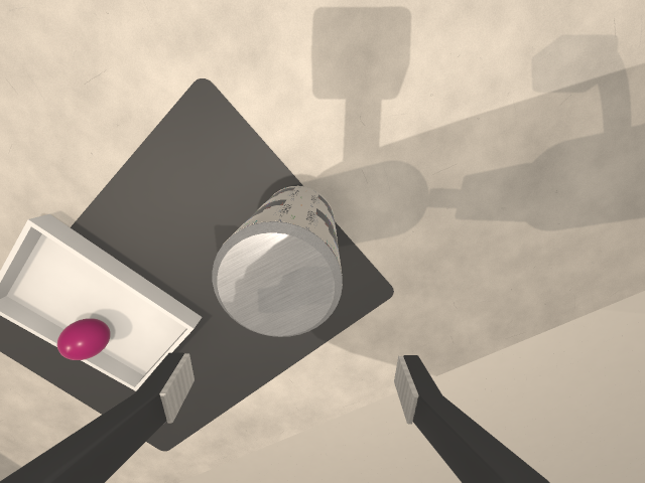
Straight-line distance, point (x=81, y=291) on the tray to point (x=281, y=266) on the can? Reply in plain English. My estimate is 27.2 centimetres.
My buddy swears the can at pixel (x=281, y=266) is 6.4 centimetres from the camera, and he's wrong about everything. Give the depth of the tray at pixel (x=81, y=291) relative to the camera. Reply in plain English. I'd estimate 26.8 centimetres.
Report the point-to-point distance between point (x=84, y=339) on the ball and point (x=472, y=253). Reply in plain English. My estimate is 38.2 centimetres.
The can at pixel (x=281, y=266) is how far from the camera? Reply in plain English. 12.5 centimetres, roughly.
